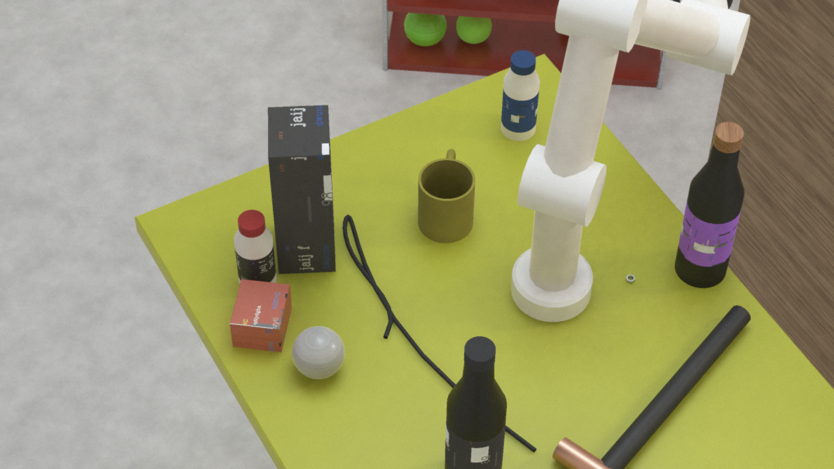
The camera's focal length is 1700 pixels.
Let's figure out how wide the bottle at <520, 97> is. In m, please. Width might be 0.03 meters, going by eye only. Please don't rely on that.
0.04 meters.

